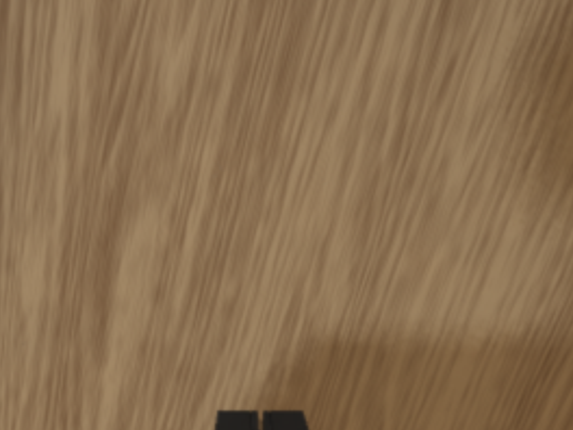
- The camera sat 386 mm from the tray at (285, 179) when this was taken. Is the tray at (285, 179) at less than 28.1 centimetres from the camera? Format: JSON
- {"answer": false}
